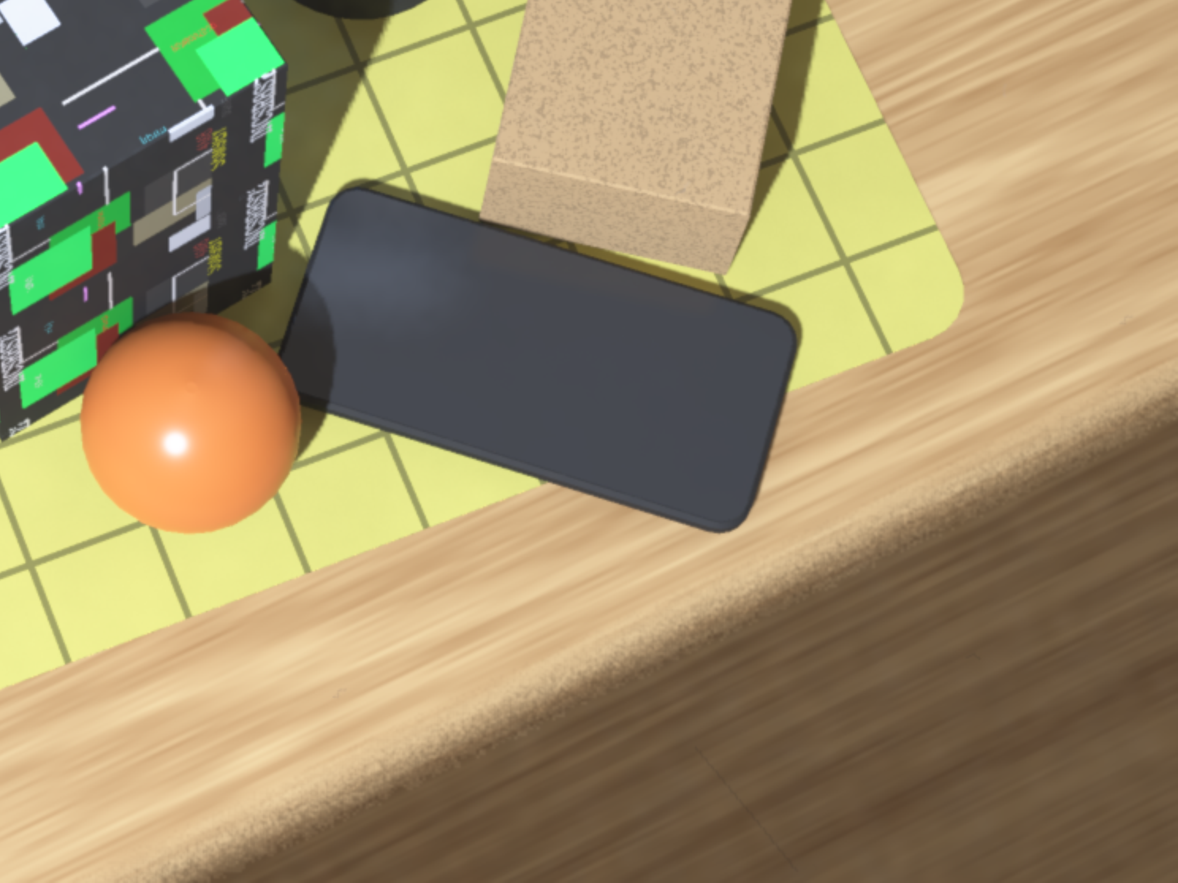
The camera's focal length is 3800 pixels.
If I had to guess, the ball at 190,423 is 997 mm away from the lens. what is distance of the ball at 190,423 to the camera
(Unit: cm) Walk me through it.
Physical span ≈ 6.5 cm
Edges: (113, 345), (268, 501)
Span in the image = √((268 - 113)² + (501 - 345)²) = 220 px
Distance = focal length · physical span / span in the image = 3800 · 6.5 / 220 = 112.3 cm
